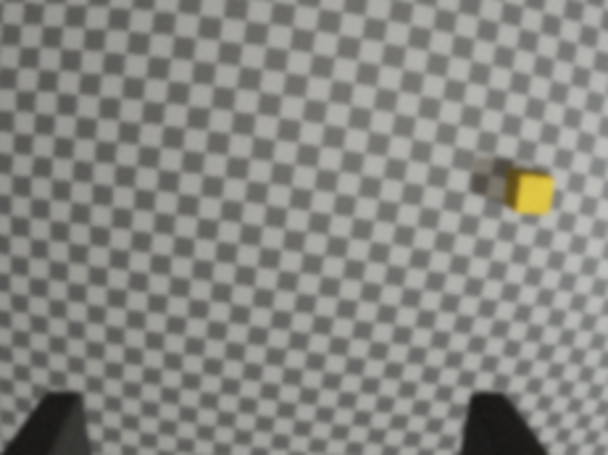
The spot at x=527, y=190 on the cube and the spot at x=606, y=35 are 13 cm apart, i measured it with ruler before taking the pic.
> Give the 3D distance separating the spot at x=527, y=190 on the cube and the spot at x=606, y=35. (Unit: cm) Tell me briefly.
It comes to 13 cm.
